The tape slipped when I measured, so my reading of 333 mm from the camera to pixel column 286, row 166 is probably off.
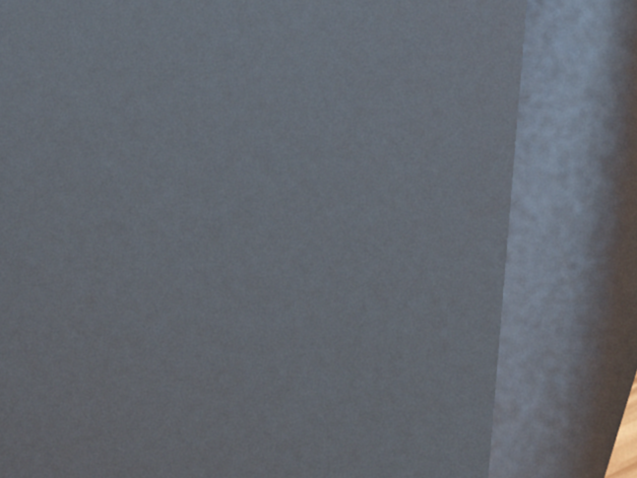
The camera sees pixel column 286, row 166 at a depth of 273 mm.
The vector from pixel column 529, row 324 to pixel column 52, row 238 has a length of 61 mm.
